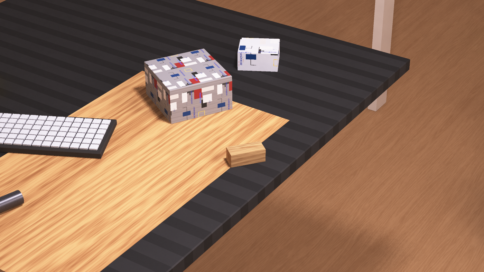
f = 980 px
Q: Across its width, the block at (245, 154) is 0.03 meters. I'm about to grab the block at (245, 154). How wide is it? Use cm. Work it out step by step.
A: True span = 3.0 cm (as stated)
So the width is 3.0 cm.
